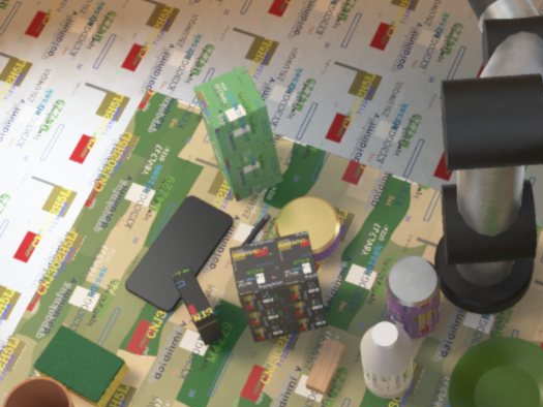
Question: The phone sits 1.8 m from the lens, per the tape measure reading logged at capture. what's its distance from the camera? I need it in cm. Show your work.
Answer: Depth ≈ 180.0 cm (as stated)
There's nothing to calculate: the depth is 180.0 cm.
